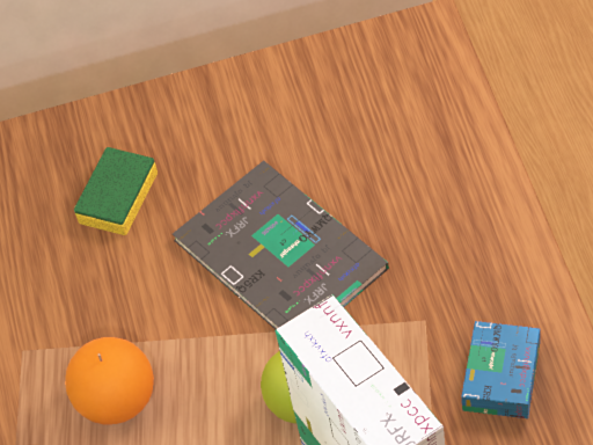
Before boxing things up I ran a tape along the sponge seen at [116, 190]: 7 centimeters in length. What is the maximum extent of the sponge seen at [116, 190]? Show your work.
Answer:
True size ≈ 7.0 cm (from the question)
There's nothing to calculate: the length is 7.0 cm.
